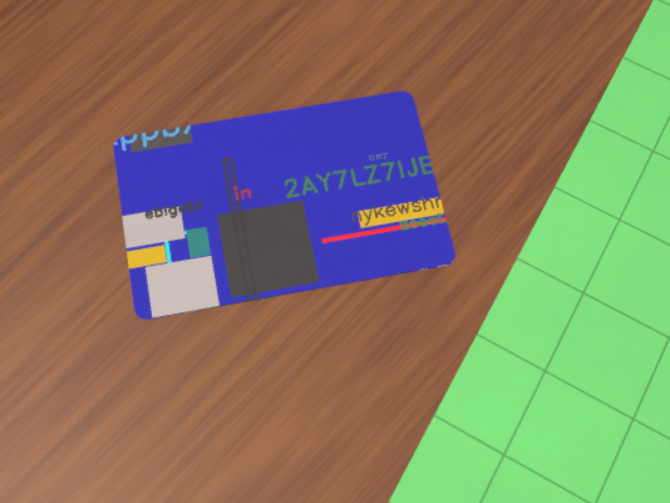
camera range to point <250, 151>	26 cm
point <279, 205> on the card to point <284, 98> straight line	3 cm
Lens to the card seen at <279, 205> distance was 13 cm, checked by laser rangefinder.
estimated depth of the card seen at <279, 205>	13 cm
